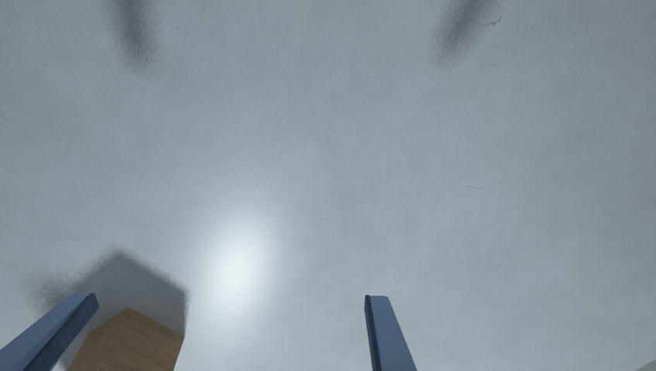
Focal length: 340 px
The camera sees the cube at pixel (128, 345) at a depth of 18cm.
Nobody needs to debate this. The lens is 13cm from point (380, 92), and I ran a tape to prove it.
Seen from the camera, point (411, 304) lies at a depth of 21cm.
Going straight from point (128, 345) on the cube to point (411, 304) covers 17cm.
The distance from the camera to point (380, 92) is 13cm.
